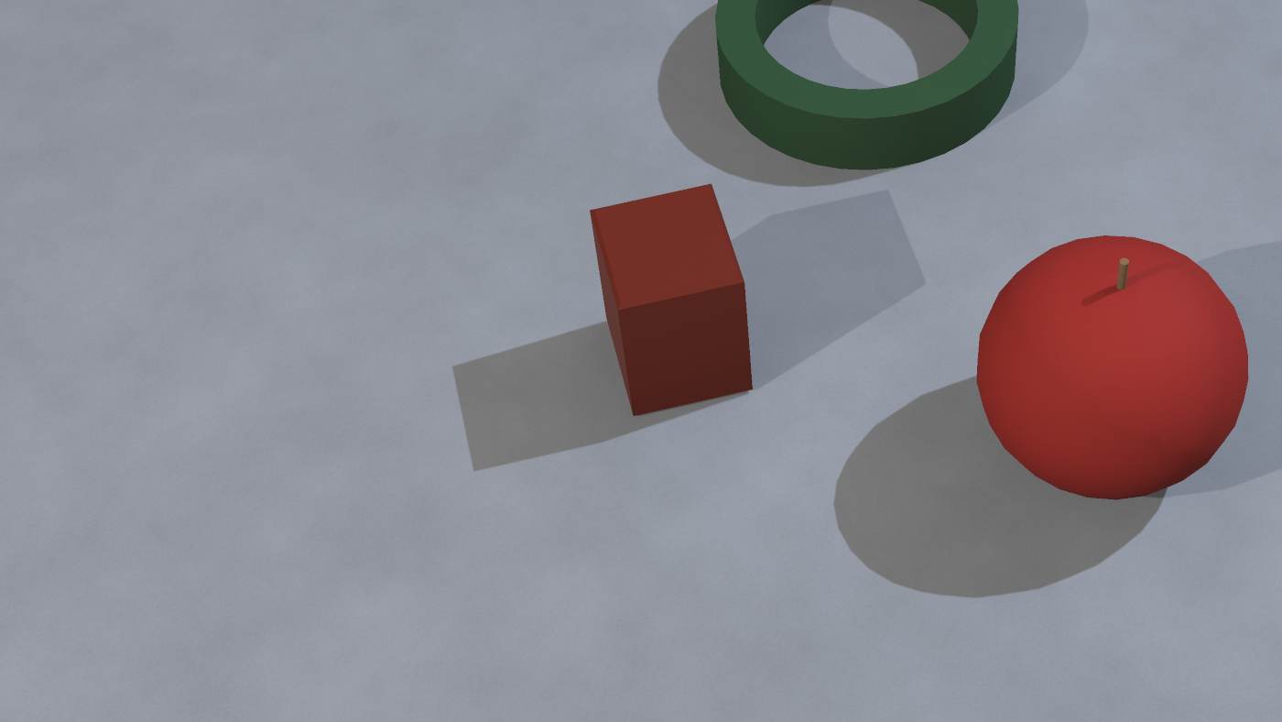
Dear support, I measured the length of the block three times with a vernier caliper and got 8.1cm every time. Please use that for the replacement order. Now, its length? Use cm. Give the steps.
Real size ≈ 8.1 cm (given)
No estimate is needed, so the answer is 8.1 cm.
